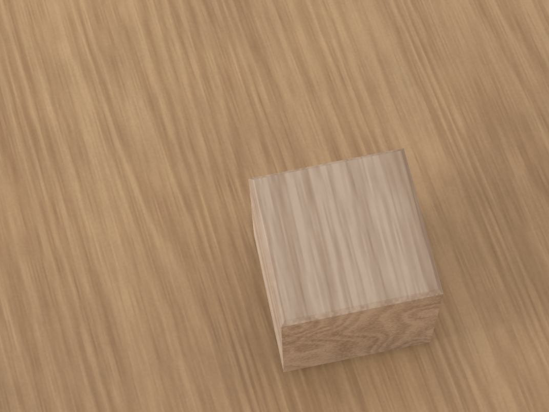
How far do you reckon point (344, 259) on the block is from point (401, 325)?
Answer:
Around 2.7 cm, point to point.
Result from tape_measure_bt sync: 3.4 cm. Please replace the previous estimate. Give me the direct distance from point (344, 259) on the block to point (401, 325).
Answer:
3.4 cm
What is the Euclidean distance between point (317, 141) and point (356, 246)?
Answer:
It comes to 8.2 cm.
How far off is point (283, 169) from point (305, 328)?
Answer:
I get 8.8 cm.
